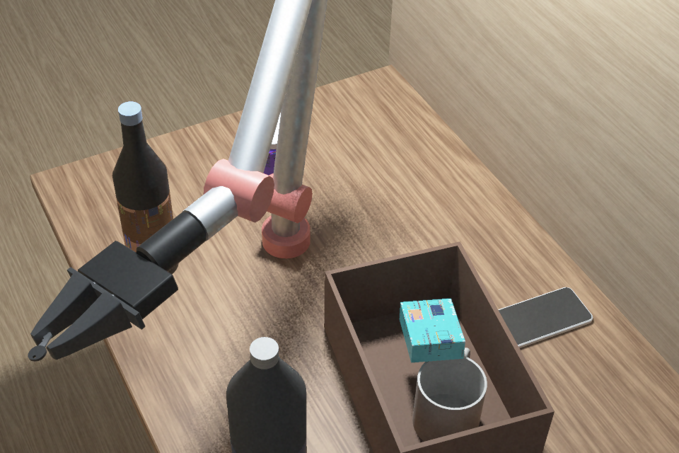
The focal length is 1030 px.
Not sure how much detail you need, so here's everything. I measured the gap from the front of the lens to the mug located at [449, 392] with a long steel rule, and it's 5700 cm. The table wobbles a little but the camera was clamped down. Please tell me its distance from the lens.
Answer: 5700 cm can't be right. It looks like about 139.9 cm.
